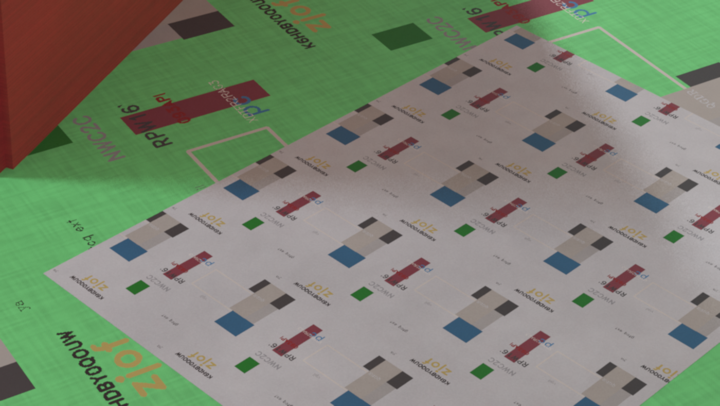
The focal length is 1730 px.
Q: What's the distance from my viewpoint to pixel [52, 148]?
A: Approximately 75.9 centimetres.
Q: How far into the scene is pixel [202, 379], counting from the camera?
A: Depth: 64.3 centimetres.
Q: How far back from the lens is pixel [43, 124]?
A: About 76.1 centimetres.
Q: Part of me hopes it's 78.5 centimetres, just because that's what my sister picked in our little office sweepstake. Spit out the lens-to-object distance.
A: I'd say 76.1 centimetres.
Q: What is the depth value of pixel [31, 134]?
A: Roughly 75.2 centimetres from the viewpoint.
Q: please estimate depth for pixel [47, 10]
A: Somewhere near 73.6 centimetres.
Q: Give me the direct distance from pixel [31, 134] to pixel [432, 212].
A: Approximately 17.7 centimetres.
